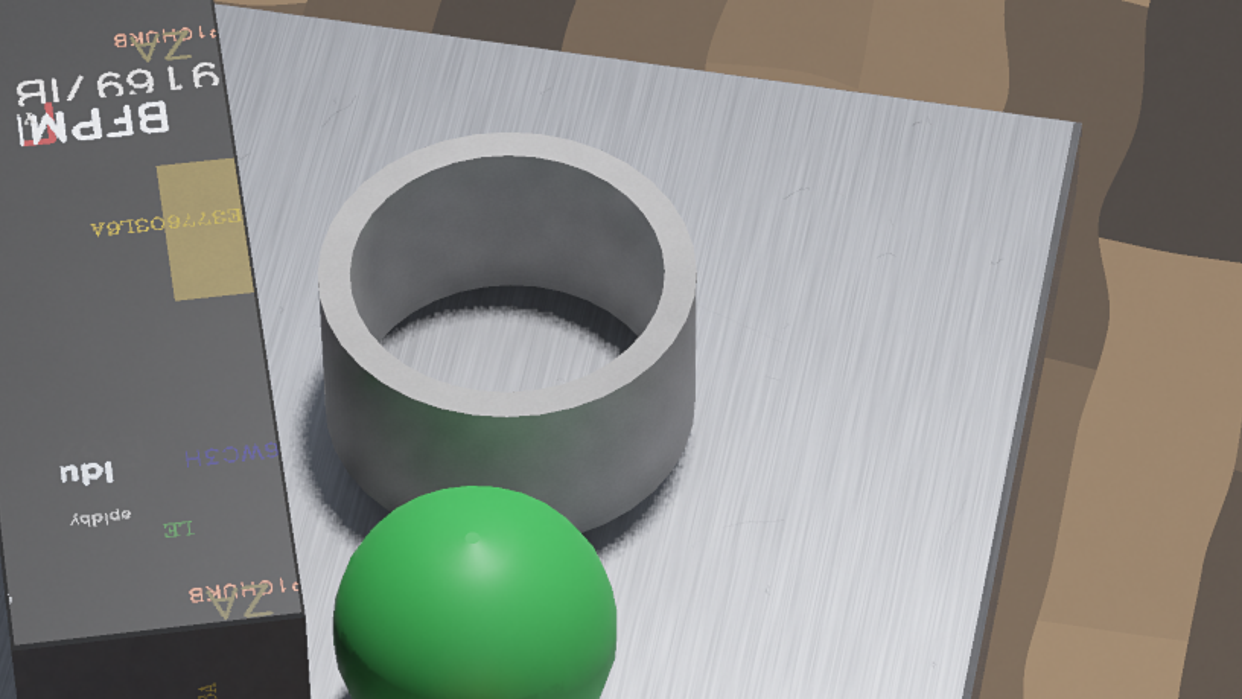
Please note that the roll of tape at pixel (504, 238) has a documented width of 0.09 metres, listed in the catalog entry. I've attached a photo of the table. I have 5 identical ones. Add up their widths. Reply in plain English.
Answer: That would be 0.45 metres.
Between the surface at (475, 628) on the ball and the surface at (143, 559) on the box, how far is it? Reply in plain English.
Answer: 0.16 metres
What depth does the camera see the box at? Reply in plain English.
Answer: That's 1.38 metres.
